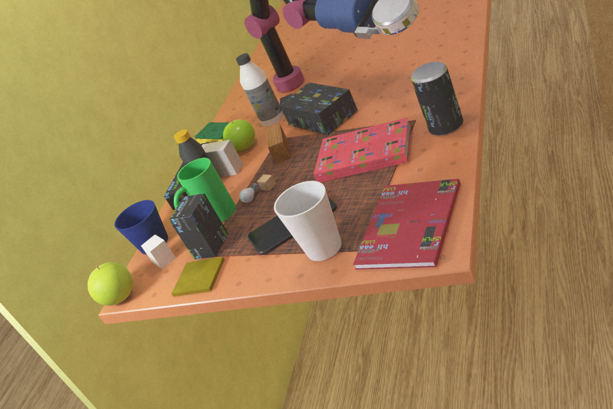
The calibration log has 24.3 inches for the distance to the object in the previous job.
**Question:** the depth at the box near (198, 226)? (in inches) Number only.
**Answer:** 47.4

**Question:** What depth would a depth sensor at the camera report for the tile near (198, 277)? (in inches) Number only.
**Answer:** 47.3

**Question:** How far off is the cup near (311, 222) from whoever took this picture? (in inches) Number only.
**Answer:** 41.6

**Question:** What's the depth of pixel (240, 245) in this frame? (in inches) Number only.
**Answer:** 48.7

